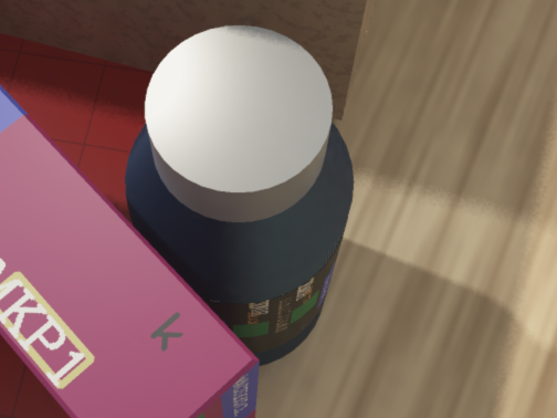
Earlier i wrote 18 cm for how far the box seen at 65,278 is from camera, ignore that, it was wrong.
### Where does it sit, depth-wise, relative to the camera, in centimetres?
Around 15.5 cm

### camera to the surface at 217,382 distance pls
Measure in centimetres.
Around 15 cm

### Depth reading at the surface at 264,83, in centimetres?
Around 15.8 cm

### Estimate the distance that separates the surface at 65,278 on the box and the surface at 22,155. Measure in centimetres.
Around 2.3 cm

